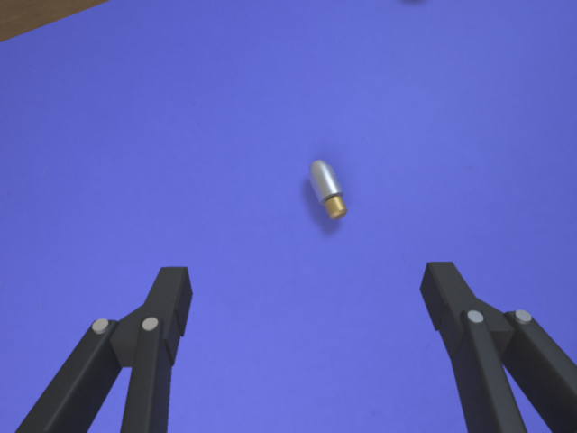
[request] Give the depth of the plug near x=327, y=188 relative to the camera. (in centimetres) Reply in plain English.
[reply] The plug near x=327, y=188 has a depth from the camera of 27.7 cm.
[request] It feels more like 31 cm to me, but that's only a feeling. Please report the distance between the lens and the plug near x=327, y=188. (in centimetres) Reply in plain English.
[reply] The distance from the camera to the plug near x=327, y=188 is 27.7 cm.
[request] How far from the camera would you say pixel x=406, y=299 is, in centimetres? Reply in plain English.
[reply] In camera coordinates, pixel x=406, y=299 has a depth of 26.7 cm.
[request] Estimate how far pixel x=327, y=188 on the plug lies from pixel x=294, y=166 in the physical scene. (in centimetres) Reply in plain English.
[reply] From pixel x=327, y=188 on the plug to pixel x=294, y=166 it is 4 cm.
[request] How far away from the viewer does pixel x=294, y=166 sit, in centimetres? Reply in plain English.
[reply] Pixel x=294, y=166 has a depth from the camera of 30.4 cm.
